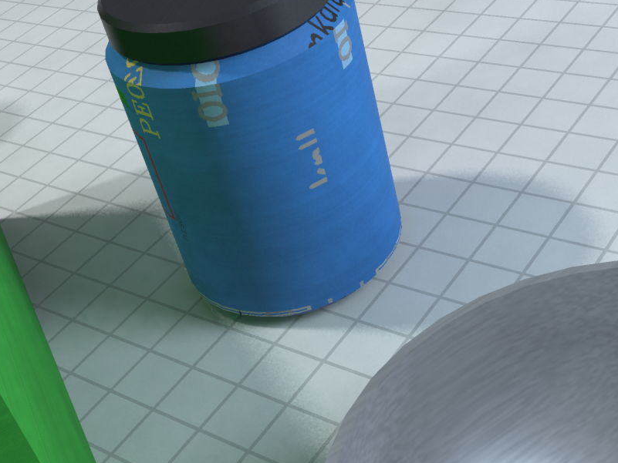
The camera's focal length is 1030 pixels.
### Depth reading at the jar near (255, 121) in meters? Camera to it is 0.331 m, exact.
0.331 m.

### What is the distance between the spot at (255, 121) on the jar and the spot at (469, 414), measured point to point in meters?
0.114 m.

